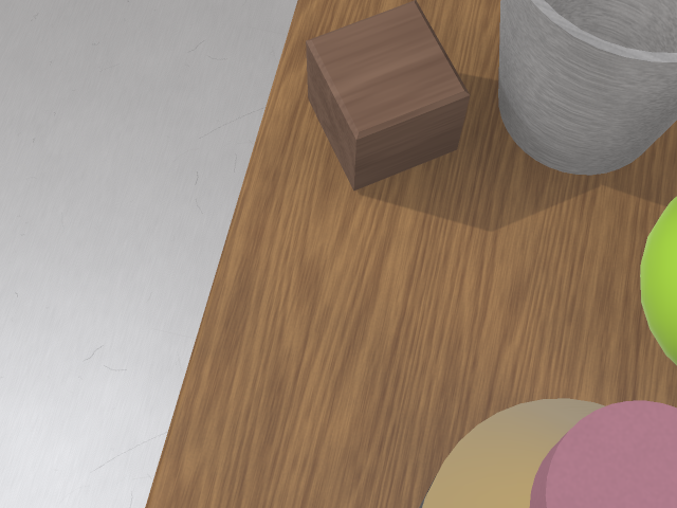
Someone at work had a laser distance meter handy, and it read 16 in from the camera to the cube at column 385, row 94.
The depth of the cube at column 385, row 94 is 16 in.
